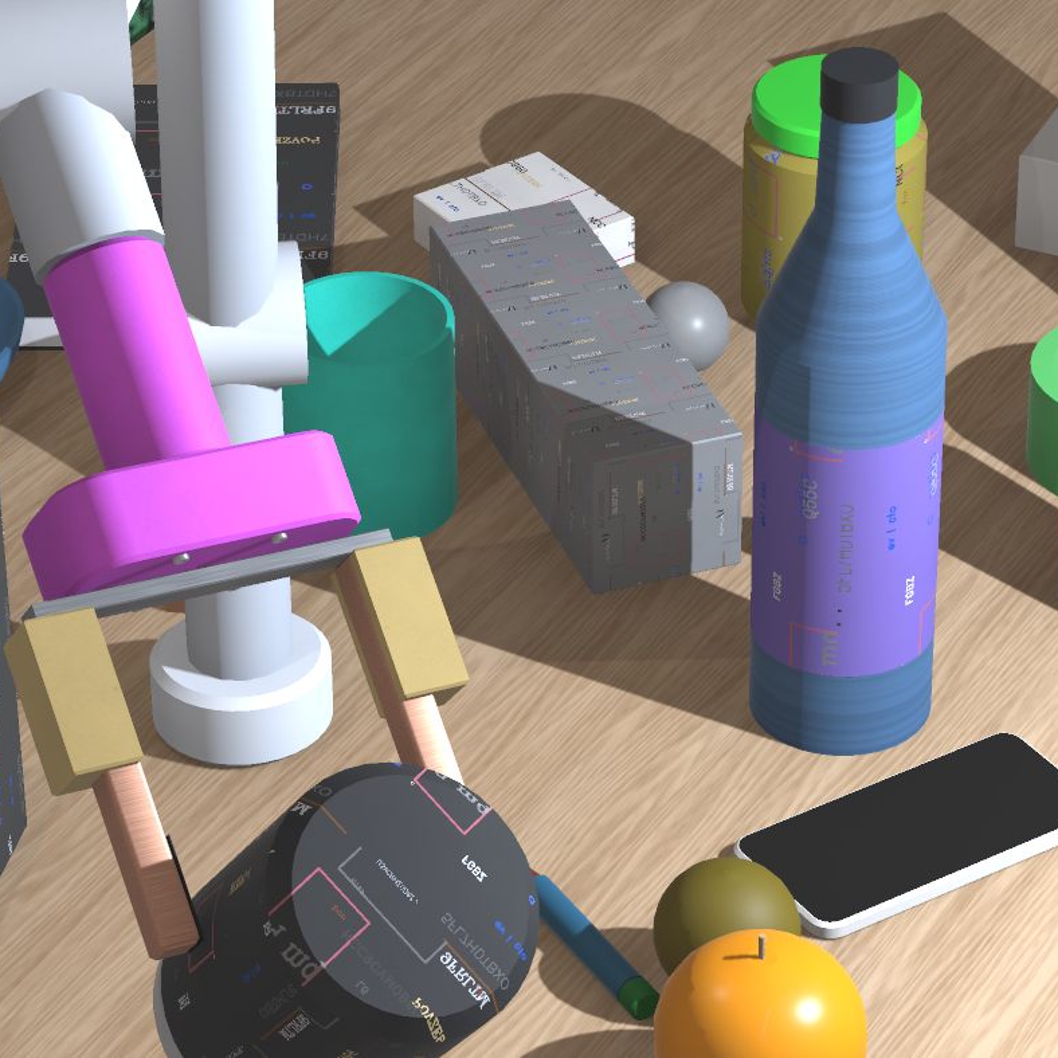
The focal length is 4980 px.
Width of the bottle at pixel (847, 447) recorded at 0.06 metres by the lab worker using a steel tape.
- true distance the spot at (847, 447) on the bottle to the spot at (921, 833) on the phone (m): 0.13
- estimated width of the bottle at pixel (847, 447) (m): 0.06
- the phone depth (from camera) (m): 1.6
